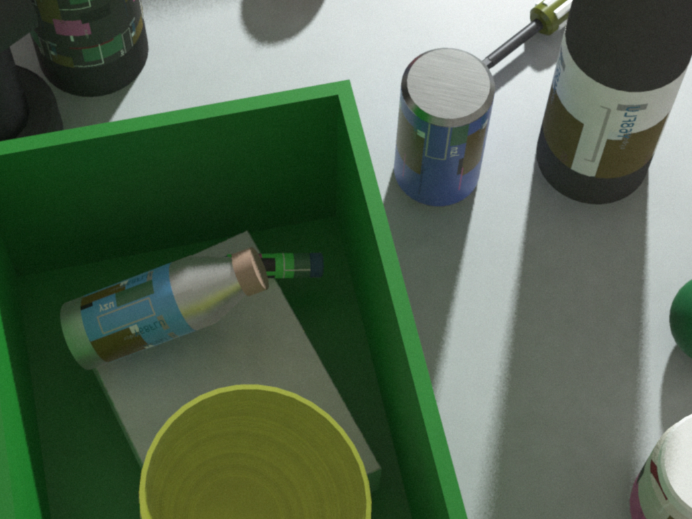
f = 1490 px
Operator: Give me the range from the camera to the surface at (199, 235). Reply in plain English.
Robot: Approximately 110.1 cm.
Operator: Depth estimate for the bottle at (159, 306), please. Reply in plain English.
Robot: Close to 96.7 cm.
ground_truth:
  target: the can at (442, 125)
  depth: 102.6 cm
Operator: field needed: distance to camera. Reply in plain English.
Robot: 102.6 cm from the camera.
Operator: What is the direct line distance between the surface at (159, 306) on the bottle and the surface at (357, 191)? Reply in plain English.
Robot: 14.9 cm
